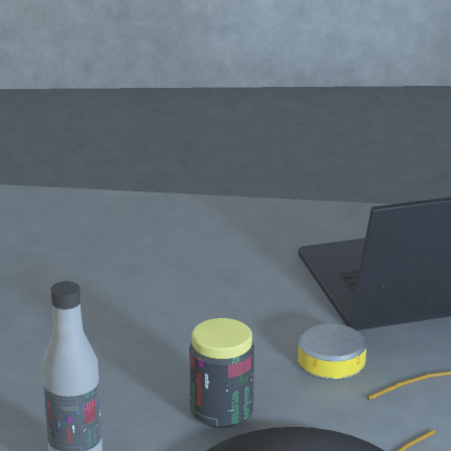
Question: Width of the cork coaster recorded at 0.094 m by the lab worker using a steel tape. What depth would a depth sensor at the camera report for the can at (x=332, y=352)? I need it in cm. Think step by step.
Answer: Actual size ≈ 8.3 cm
Endpoints: (298, 351), (365, 351)
Size in pixels = 365 - 298 = 67 px
Focal length ≈ 1410 px
Distance = focal length × actual size / size in pixels = 1410 × 8.3 / 67 = 174.7 cm
